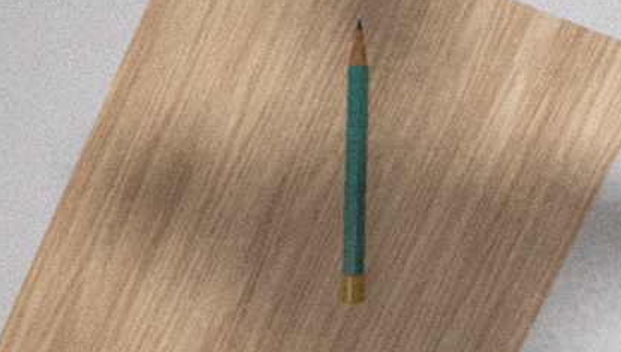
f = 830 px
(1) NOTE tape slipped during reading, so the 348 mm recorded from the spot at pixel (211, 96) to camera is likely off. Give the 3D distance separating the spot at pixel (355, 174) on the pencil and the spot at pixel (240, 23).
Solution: Close to 98 mm.
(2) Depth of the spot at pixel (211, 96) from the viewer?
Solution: The camera is 394 mm from the spot at pixel (211, 96).
